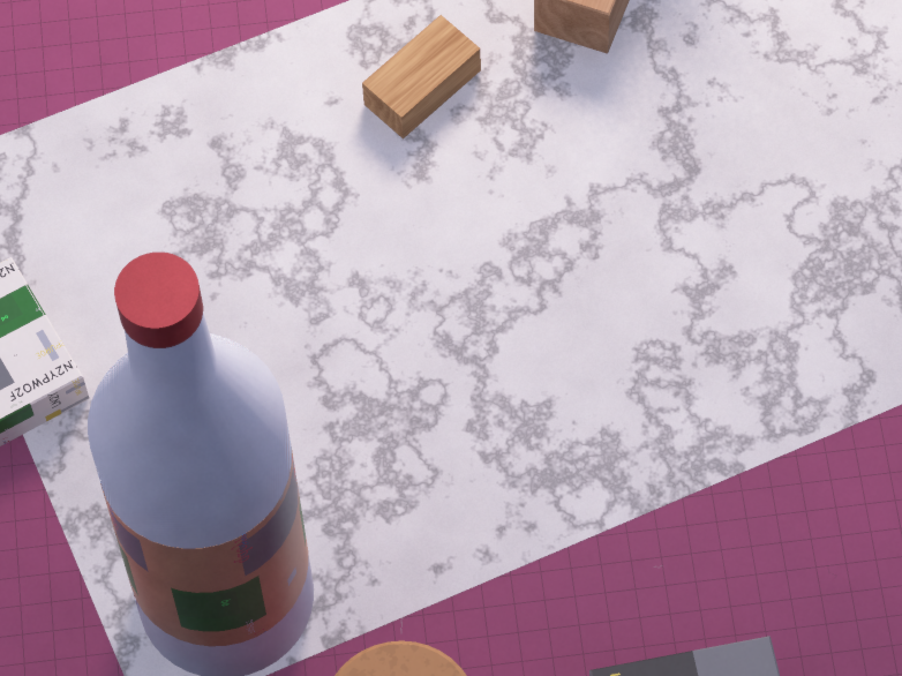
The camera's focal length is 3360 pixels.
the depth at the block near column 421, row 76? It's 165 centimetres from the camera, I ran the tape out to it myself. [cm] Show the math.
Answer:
Depth = 165.0 cm (from the question)
So the depth is 165.0 cm.
